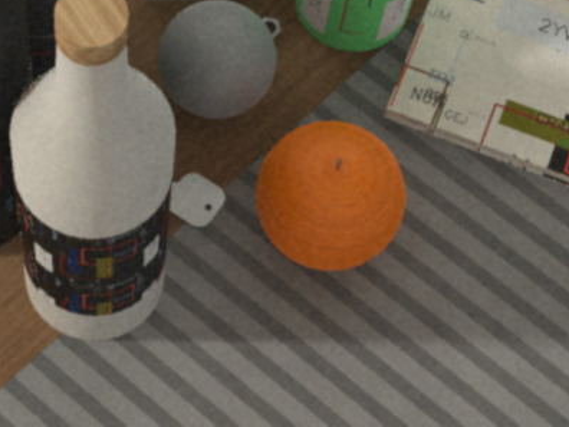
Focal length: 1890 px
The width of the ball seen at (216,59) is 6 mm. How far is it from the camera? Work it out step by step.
6 mm can't be right, so I'll go by the picture.
True size ≈ 6.4 cm
Edge pixels: (158, 58), (275, 58)
Size in the image = 275 − 158 = 117 px
Depth = focal length × true size / size in the image = 1890 × 6.4 / 117 = 103.4 cm
